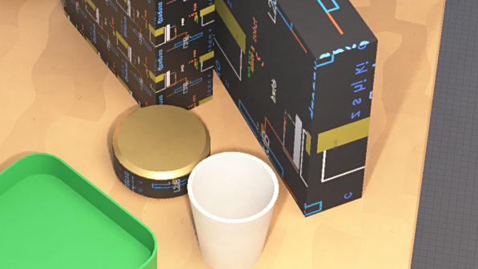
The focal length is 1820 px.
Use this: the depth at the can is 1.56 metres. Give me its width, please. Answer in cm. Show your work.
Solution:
Distance = 156.0 cm, as given
Opposite edges: (113, 152), (210, 152)
Apparent size = 210 - 113 = 97 px
True size = distance * apparent size / focal length = 156.0 * 97 / 1820 = 8.3 cm
